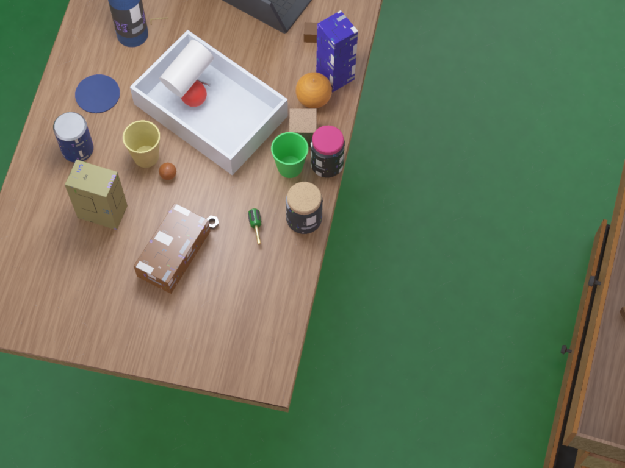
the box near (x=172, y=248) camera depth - 8 feet
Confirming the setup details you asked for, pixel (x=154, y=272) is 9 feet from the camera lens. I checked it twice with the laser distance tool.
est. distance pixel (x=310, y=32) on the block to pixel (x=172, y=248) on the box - 2 feet
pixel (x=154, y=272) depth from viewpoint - 9 feet
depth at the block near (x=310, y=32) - 10 feet
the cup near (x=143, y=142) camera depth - 10 feet
